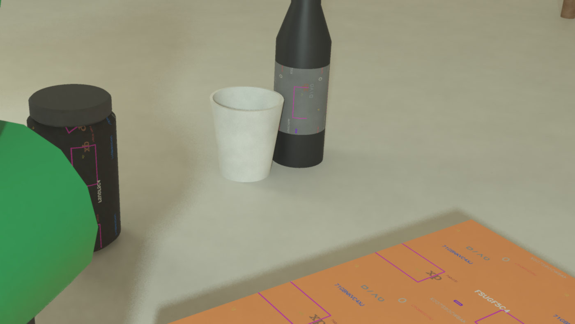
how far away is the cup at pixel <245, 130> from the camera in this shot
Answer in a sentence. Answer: It's 80.5 centimeters away.
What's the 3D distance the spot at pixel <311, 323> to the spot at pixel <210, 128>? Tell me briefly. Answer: Looks like 48.3 centimeters.
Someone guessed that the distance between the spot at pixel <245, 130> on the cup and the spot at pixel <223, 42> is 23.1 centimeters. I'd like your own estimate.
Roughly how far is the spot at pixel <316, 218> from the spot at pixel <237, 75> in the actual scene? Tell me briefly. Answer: Looks like 44 centimeters.
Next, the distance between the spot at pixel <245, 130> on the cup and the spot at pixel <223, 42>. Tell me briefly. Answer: Just about 53.9 centimeters.
